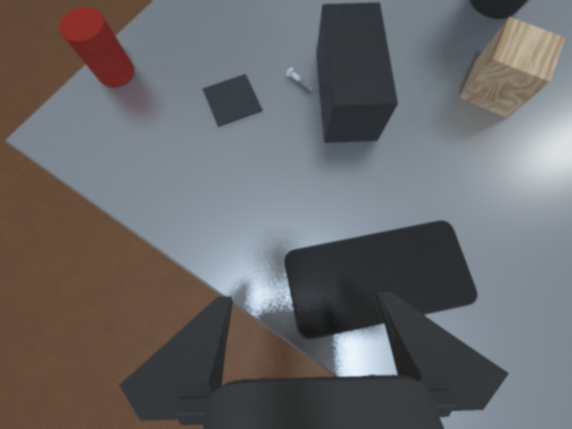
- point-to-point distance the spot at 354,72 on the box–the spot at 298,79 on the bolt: 8 centimetres.
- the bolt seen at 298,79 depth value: 32.3 centimetres.
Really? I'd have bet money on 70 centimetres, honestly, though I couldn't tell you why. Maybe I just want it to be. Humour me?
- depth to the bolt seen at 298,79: 32.3 centimetres.
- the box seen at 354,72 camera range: 26.1 centimetres.
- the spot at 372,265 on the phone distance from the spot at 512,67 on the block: 21.6 centimetres.
